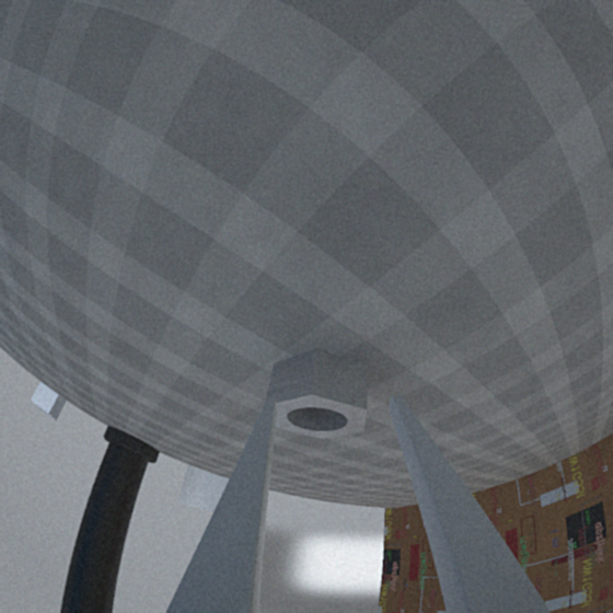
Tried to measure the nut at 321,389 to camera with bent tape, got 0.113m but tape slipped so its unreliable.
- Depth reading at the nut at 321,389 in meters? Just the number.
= 0.09
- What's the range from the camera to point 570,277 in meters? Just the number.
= 0.064
